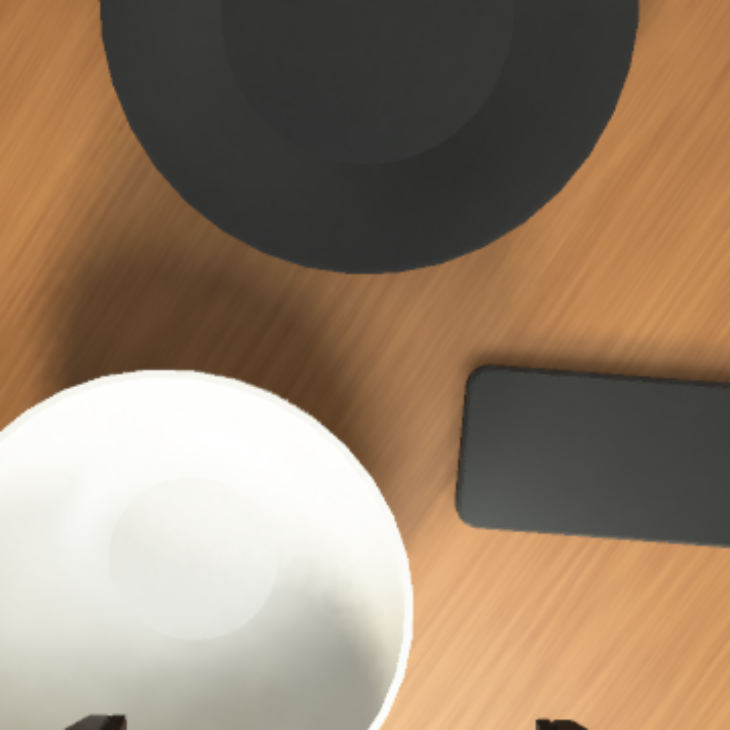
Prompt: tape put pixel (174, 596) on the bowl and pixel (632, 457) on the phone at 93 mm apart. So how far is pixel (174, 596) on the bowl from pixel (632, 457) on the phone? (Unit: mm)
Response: 93 mm

